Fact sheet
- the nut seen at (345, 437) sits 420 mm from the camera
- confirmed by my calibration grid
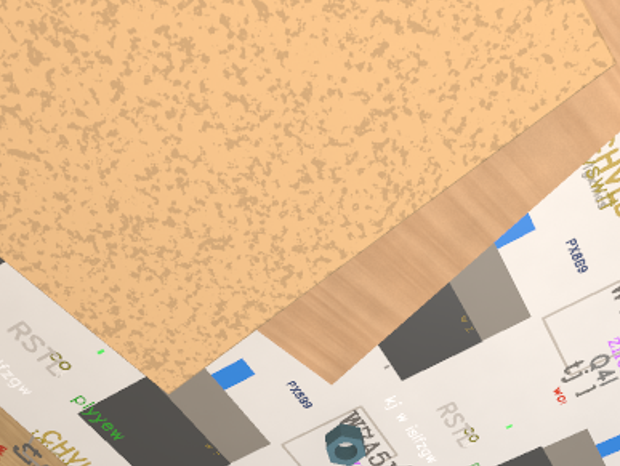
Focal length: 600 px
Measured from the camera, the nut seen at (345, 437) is 420 mm away.
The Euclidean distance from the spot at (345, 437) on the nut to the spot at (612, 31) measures 307 mm.
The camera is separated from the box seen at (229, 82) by 249 mm.
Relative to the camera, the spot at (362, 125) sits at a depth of 254 mm.
